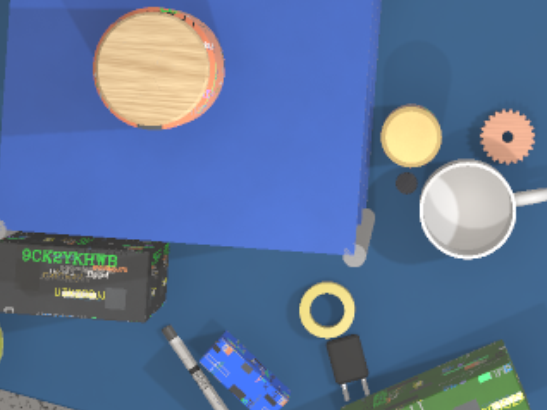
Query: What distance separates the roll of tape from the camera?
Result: 2.77 meters.
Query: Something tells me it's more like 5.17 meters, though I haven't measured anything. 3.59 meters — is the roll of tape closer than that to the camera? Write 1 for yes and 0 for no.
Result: 1
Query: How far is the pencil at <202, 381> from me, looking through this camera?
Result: 2.78 meters.
